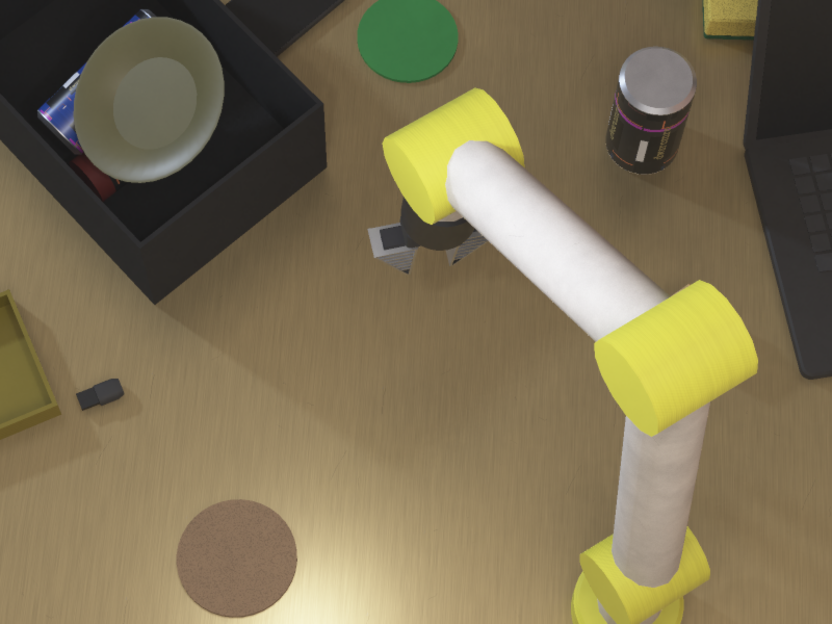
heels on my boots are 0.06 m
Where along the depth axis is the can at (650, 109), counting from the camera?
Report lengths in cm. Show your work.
Real span ~ 6.4 cm
Edges: (613, 101), (686, 119)
Apparent span = sqrt((686 - 613)**2 + (119 - 101)**2) = 75 px
Focal length ~ 2060 px
Depth = focal length * real span / apparent span = 2060 * 6.4 / 75 = 175.8 cm
